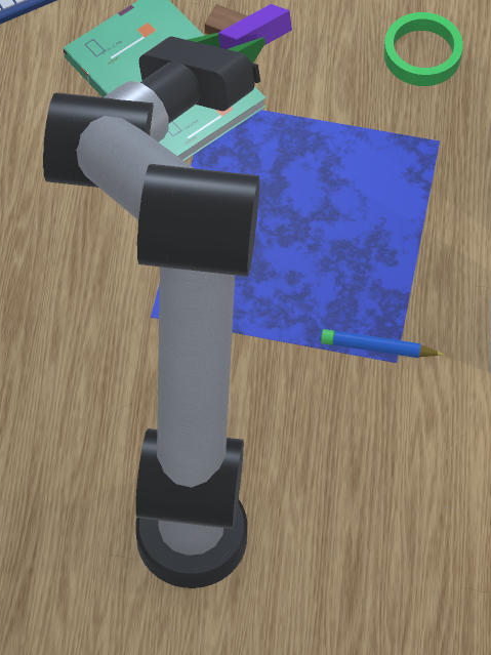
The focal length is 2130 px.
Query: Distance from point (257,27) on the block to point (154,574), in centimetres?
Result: 61
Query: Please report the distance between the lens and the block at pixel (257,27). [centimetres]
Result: 233
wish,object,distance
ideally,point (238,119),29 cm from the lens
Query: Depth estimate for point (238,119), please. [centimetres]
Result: 260
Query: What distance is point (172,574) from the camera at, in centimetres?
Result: 228
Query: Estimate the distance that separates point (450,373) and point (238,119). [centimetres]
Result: 42
